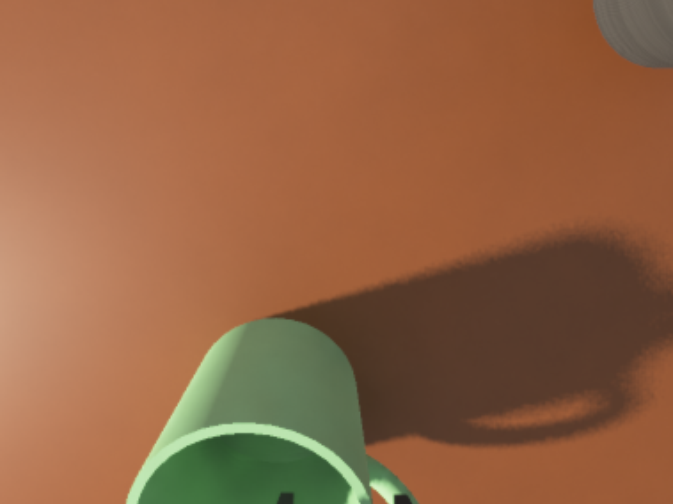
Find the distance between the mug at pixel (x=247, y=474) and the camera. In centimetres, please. 20.4
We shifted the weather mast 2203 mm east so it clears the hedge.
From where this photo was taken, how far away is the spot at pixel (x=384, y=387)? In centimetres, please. 21.5
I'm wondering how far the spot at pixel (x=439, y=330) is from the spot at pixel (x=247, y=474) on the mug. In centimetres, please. 10.5
